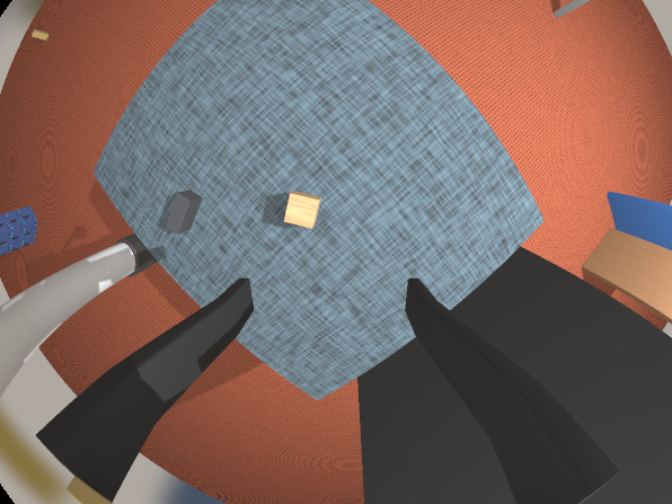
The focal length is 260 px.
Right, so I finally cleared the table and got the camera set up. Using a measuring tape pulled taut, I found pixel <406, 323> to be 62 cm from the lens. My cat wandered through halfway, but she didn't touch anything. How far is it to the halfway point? 31 cm
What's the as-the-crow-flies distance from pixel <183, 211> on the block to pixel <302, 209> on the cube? 27 cm
